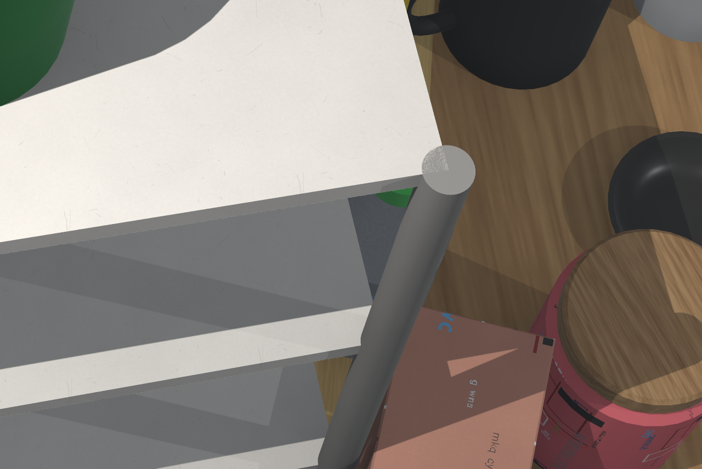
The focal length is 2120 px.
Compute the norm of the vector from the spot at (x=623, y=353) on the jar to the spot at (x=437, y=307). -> Around 15.3 cm
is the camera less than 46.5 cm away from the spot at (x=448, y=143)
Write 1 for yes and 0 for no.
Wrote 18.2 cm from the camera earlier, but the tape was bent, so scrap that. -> 0
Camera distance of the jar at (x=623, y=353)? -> Around 90.8 cm
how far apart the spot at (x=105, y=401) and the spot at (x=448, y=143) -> Around 29.6 cm
